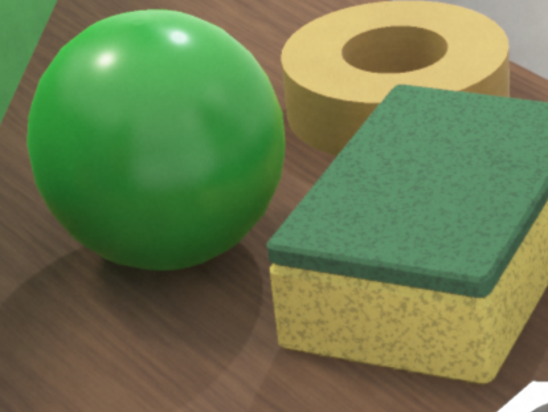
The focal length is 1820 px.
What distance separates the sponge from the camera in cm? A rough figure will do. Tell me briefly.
Depth: 44 cm.
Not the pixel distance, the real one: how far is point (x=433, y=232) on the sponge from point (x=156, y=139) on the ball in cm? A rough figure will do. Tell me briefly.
Around 7 cm, point to point.
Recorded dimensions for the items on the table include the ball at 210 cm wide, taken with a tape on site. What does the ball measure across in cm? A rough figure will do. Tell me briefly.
I think there's been a mix-up: it looks like 6 cm, not 210 cm.
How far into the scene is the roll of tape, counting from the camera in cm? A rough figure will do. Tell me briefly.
Its depth is about 56 cm.
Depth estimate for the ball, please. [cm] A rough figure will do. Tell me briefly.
44 cm.
